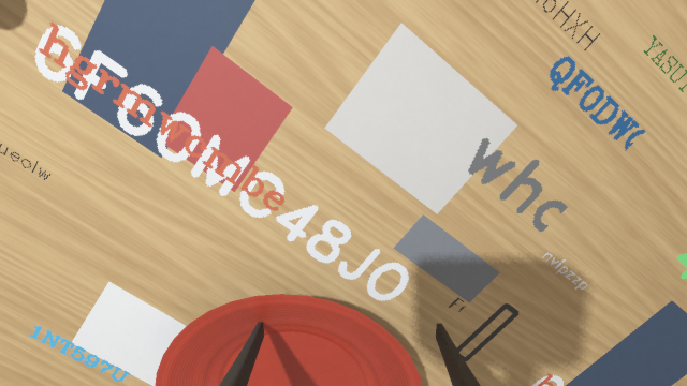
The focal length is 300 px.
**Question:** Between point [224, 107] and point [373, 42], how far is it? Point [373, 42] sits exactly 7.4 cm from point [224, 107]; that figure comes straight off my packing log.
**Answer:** 7.4 cm

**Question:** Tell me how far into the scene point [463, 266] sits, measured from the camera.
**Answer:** About 16.5 cm

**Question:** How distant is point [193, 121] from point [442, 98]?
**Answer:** About 11.7 cm

